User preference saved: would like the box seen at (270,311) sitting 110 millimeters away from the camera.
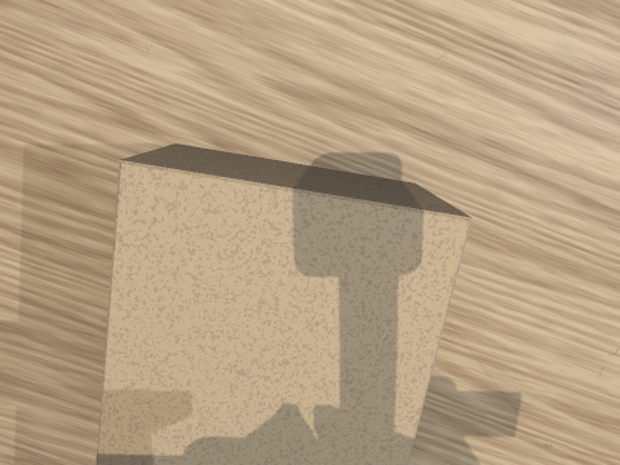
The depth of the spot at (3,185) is 181 millimeters.
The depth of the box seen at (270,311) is 130 millimeters.
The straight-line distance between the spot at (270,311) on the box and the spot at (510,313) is 116 millimeters.
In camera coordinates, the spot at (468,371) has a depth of 206 millimeters.
